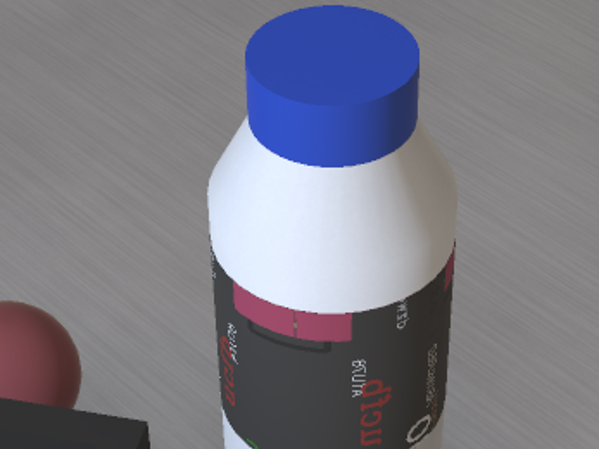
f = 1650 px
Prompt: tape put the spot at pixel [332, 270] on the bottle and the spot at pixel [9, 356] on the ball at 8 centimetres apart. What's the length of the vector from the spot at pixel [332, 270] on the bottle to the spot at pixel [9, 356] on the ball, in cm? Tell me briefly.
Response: 8 cm, going by the figure you gave.

